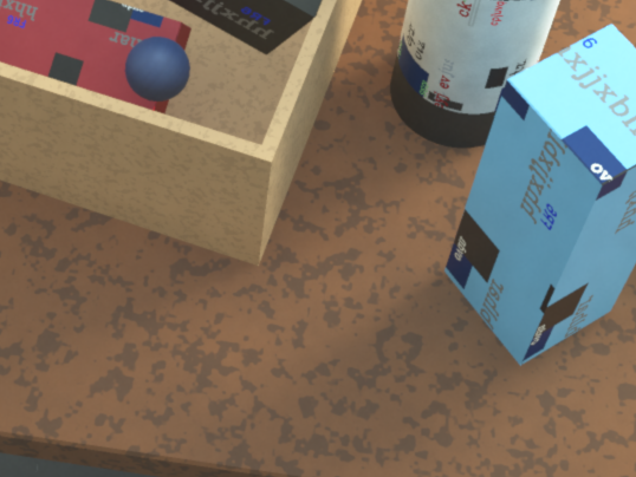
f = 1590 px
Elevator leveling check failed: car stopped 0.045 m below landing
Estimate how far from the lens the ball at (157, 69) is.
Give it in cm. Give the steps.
Physical size ≈ 3.8 cm
Edge pixels: (125, 69), (189, 69)
Size in the image = 189 - 125 = 64 px
Distance from the camera = focal length * physical size / size in the image = 1590 * 3.8 / 64 = 94.4 cm
